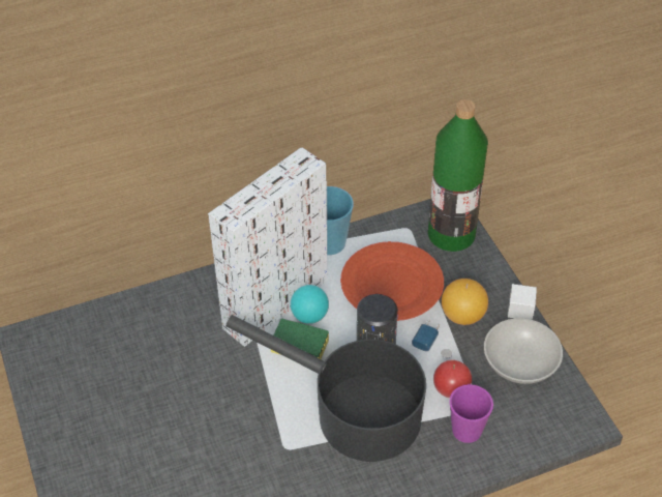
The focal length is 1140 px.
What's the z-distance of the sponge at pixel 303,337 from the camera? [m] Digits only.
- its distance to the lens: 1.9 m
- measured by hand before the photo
1.9
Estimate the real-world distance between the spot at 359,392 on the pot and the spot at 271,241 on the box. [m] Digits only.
0.29
